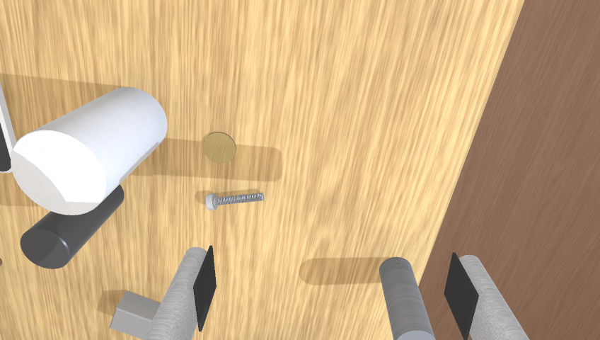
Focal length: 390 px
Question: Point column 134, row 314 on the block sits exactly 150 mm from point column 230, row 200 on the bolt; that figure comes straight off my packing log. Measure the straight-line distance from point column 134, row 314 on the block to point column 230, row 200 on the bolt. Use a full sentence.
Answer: The segment joining point column 134, row 314 on the block and point column 230, row 200 on the bolt has a length of 150 mm.

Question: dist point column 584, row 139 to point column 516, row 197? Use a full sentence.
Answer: In the real scene, point column 584, row 139 and point column 516, row 197 are separated by 312 mm, point to point.

